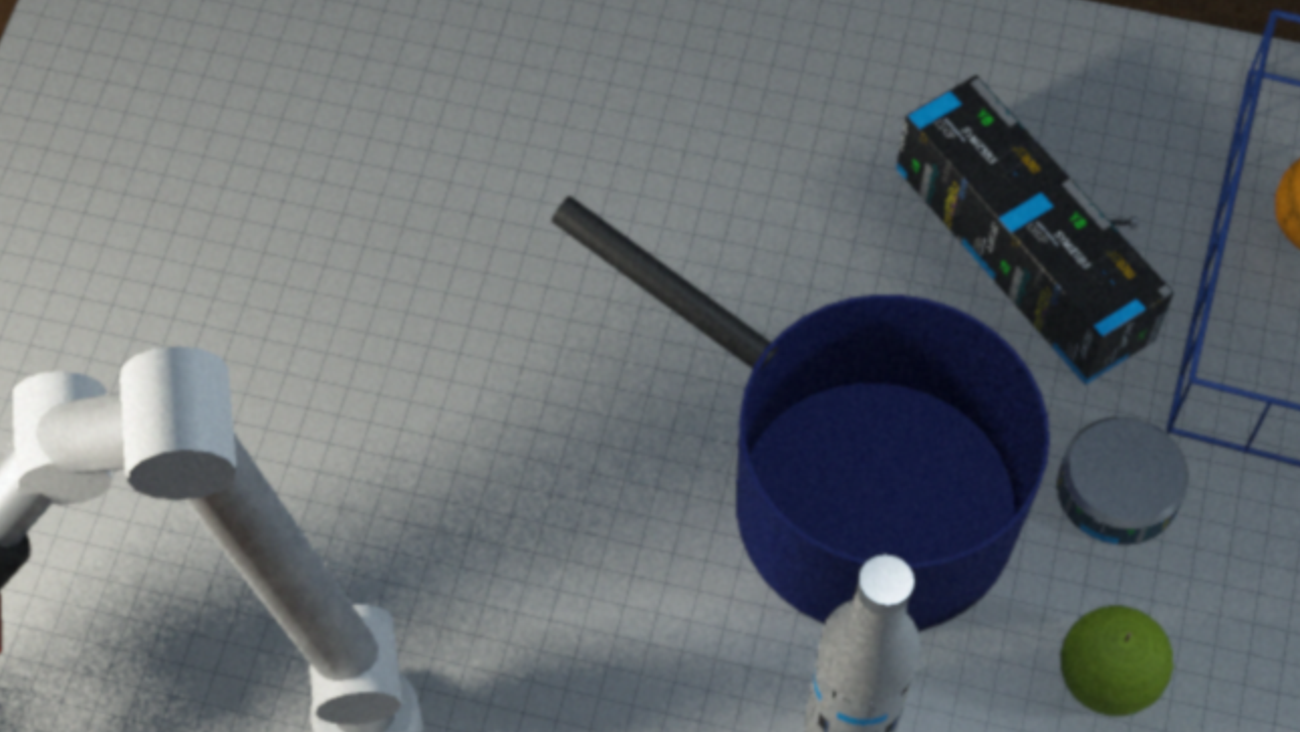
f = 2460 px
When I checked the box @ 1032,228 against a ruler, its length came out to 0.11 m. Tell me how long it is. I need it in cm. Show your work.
True span = 11.0 cm (as stated)
No estimate is needed, so the answer is 11.0 cm.
